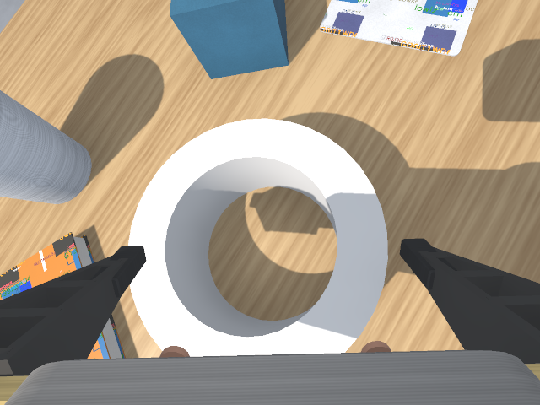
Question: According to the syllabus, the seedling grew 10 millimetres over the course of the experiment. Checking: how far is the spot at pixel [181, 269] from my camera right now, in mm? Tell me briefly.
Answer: I'd estimate 148 millimetres.

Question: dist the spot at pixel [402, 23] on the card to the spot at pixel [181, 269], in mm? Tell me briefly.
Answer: Roughly 195 millimetres.

